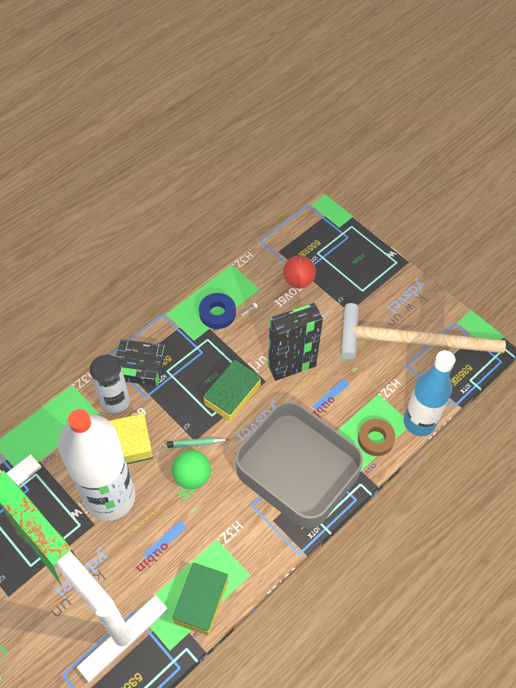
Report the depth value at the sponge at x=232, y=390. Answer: 5 feet
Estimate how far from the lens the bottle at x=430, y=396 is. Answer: 5 feet
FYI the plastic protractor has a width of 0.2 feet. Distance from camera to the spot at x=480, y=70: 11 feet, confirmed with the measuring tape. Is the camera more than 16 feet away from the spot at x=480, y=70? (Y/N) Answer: N
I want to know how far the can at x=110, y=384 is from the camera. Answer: 5 feet
